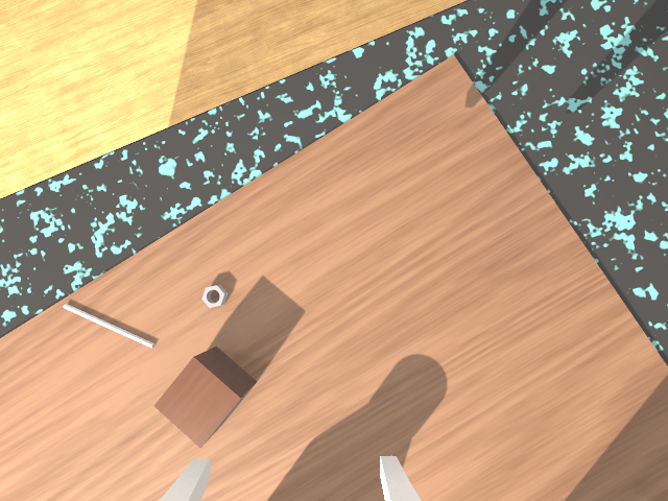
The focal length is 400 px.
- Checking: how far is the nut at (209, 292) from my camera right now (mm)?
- 251 mm
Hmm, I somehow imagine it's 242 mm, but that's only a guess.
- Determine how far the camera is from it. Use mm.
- 251 mm
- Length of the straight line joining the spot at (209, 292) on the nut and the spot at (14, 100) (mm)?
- 1342 mm
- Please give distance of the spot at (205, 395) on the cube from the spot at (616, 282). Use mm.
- 250 mm
